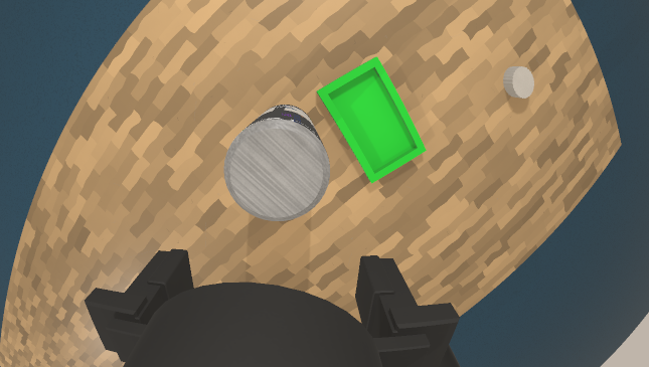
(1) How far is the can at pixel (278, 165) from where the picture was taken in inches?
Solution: 5.5 inches
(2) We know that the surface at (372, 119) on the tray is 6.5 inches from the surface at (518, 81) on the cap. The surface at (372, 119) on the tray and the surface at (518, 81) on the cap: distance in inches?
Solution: 6.5 inches
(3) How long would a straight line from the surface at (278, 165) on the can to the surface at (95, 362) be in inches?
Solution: 21.6 inches
